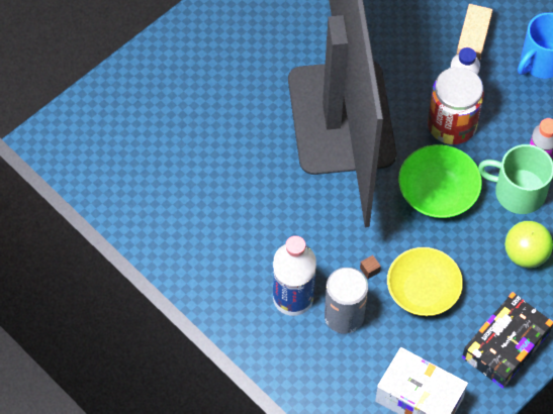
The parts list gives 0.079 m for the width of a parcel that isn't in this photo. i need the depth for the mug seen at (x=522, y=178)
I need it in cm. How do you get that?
Physical span ≈ 10.6 cm
Endpoints: (496, 192), (552, 164)
Span in the image = √((552 - 496)² + (192 - 164)²) = 63 px
Focal length ≈ 1740 px
Depth = focal length × physical span / span in the image = 1740 × 10.6 / 63 = 292.8 cm
